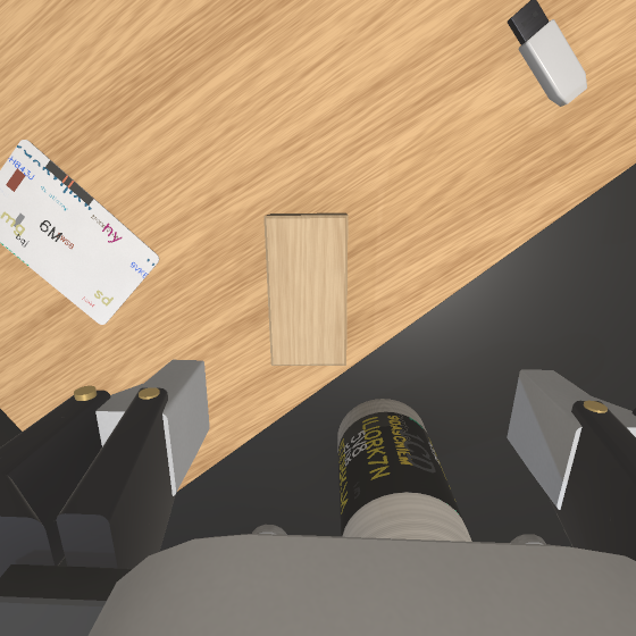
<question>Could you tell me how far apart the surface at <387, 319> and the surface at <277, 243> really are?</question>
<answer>7.6 cm</answer>
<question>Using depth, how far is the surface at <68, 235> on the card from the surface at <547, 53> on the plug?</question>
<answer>24.5 cm</answer>
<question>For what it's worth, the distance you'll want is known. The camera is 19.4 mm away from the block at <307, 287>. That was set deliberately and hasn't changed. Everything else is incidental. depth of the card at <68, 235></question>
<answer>21.3 cm</answer>
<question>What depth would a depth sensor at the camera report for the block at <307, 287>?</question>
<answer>About 19.4 cm, going by the photo. Is 19.4 mm a typo?</answer>
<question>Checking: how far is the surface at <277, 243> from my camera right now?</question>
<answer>18.8 cm</answer>
